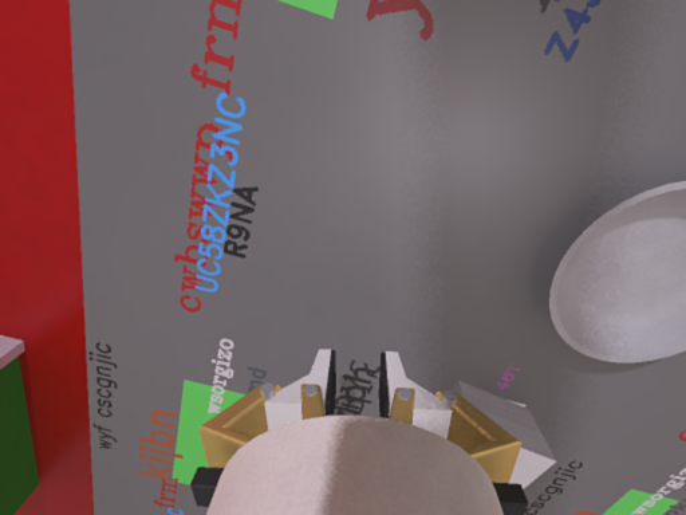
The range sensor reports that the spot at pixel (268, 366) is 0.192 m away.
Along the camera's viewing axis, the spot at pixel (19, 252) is 0.891 m out.
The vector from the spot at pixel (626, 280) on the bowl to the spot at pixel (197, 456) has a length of 0.267 m.
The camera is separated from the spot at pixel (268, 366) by 0.192 m.
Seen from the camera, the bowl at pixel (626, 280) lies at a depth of 0.155 m.
